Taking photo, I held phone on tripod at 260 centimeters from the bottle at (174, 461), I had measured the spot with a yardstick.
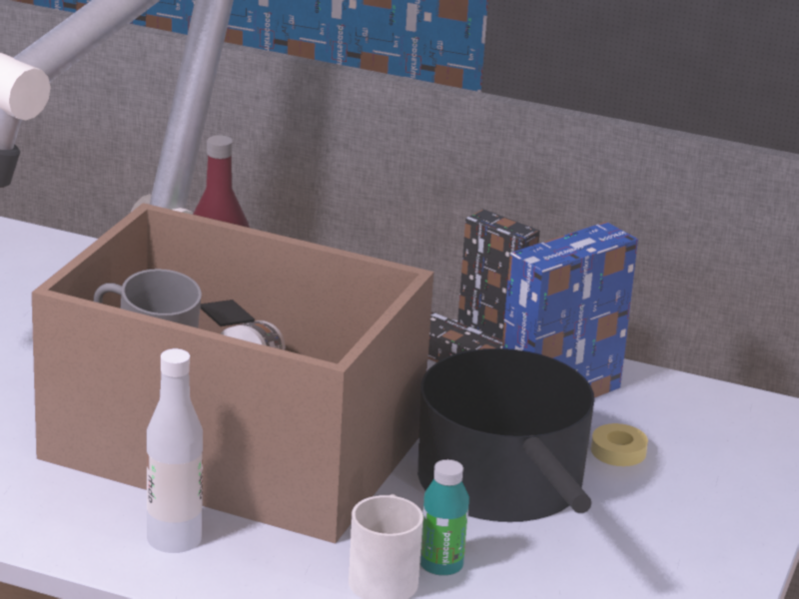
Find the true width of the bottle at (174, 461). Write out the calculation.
Depth ≈ 260.0 cm (from the question)
Endpoints: (147, 451), (202, 451)
Size in pixels = 202 − 147 = 55 px
Focal length ≈ 2160 px
Physical size = depth × size in pixels / focal length = 260.0 × 55 / 2160 = 6.6 cm
